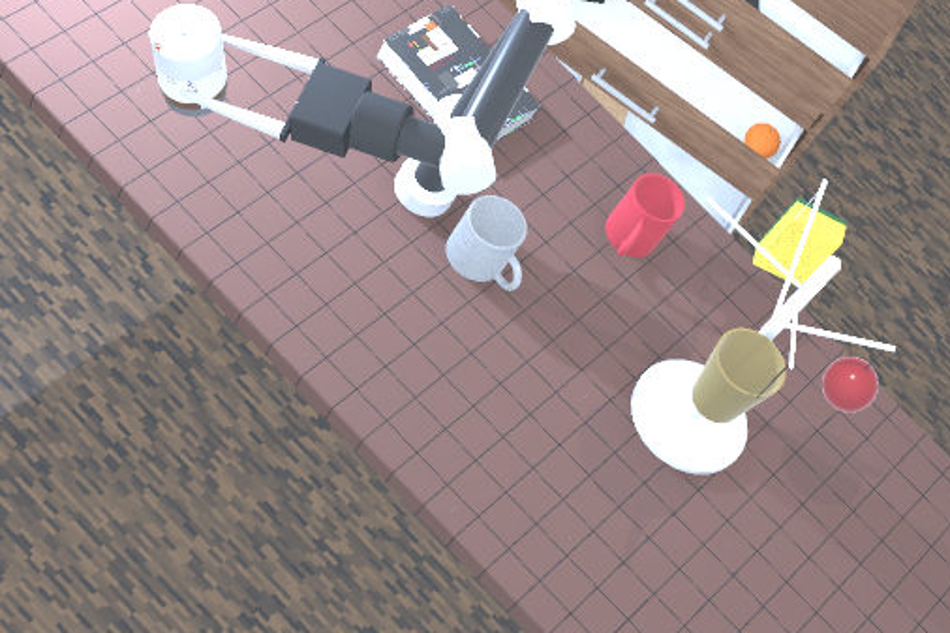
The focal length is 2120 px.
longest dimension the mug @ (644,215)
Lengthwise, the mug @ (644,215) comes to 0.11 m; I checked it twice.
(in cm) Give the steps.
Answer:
Physical size = 11.0 cm (as stated)
There's nothing to calculate: the length is 11.0 cm.
